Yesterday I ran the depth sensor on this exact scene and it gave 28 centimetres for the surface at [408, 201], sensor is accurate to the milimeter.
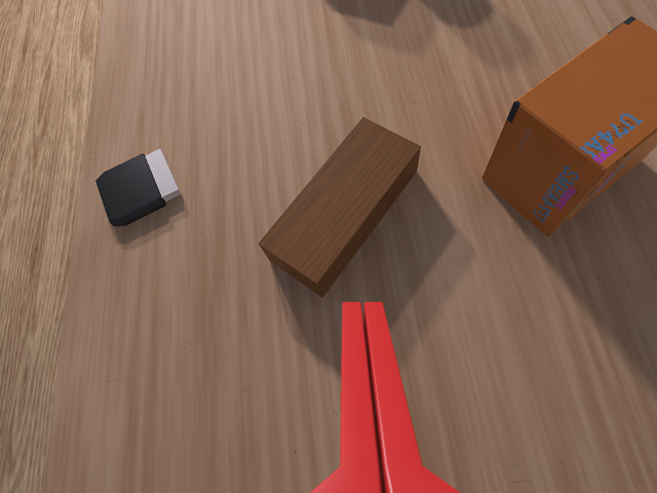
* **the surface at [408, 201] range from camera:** 28 centimetres
